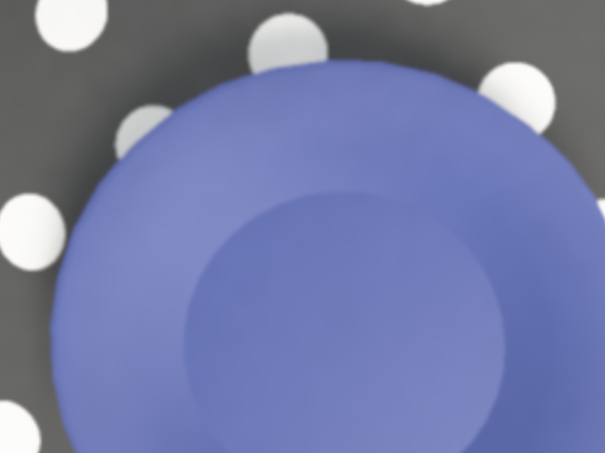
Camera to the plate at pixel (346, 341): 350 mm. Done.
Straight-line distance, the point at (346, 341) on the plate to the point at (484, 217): 77 mm.
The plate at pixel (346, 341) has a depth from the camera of 350 mm.
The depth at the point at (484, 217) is 335 mm.
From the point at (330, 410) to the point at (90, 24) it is 193 mm.
